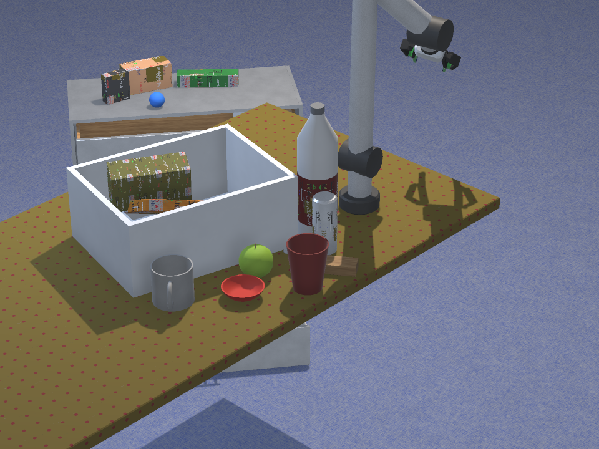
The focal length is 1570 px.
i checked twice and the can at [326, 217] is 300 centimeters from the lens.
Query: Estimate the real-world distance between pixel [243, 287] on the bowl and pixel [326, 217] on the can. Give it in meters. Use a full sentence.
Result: From pixel [243, 287] on the bowl to pixel [326, 217] on the can it is 0.21m.
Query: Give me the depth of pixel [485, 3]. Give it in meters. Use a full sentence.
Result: The distance from the camera to pixel [485, 3] is 6.21m.
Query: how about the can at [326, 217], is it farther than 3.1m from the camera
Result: Nope.
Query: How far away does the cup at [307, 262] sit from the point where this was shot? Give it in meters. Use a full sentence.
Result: Seen from the camera, the cup at [307, 262] lies at a depth of 2.88m.
